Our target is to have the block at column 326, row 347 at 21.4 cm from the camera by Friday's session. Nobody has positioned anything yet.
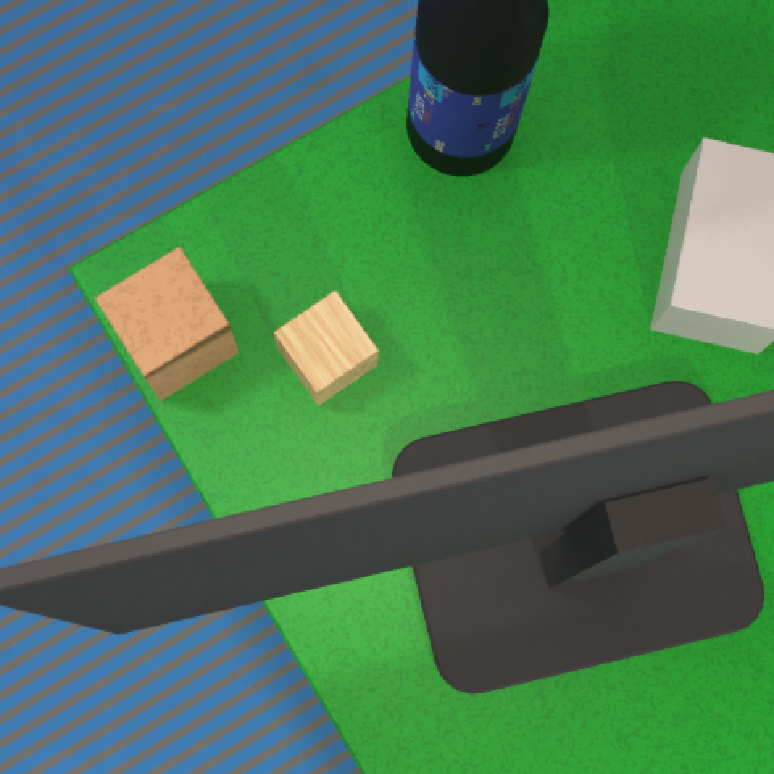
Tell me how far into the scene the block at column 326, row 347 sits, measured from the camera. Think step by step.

Actual span ≈ 5.1 cm
Edge pixels: (294, 370), (359, 325)
Apparent span = √((359 − 294)² + (370 − 325)²) = 79 px
Focal length ≈ 1590 px
Distance from the camera = focal length × actual span / apparent span = 1590 × 5.1 / 79 = 102.6 cm
